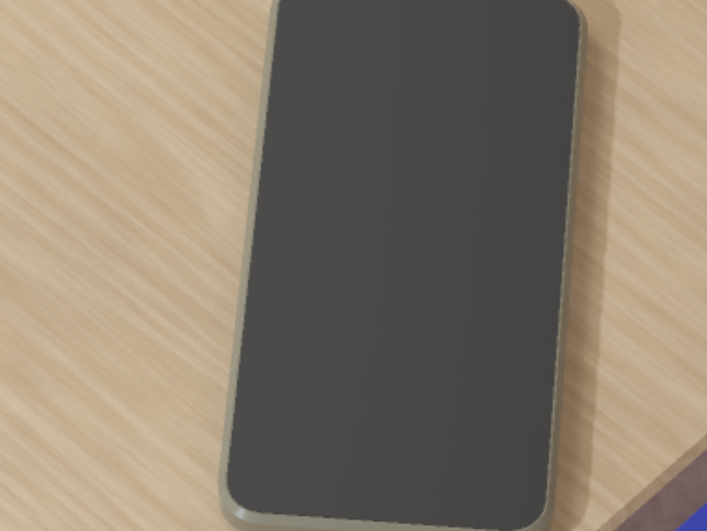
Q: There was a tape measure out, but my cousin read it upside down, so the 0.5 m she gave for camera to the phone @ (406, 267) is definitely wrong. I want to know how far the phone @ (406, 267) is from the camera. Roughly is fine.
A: Around 1.4 m.
